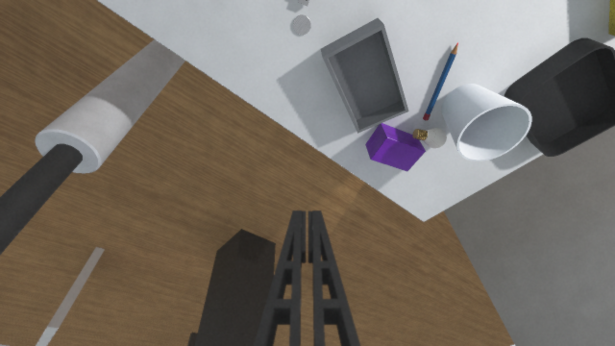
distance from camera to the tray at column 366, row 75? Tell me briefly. Its depth is about 383 millimeters.
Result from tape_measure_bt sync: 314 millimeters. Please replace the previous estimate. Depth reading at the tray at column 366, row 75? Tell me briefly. You said it's 314 millimeters.
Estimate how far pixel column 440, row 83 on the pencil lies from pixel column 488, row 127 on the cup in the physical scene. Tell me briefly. 84 millimeters
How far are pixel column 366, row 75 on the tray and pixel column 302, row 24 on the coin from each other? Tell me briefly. 92 millimeters
